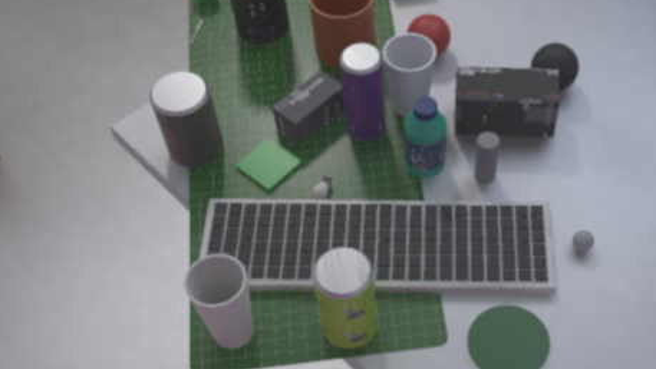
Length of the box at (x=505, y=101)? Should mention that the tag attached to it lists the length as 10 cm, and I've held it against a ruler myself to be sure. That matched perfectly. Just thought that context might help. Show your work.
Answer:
Physical size ≈ 10.0 cm (your figure)
So the length is 10.0 cm.
